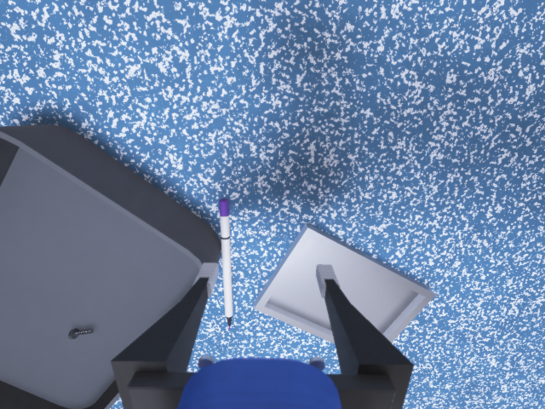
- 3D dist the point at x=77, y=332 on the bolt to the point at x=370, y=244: 301mm
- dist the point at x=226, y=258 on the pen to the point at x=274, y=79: 153mm
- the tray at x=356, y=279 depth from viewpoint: 243mm
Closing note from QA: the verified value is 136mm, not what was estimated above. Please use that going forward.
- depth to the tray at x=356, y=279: 136mm
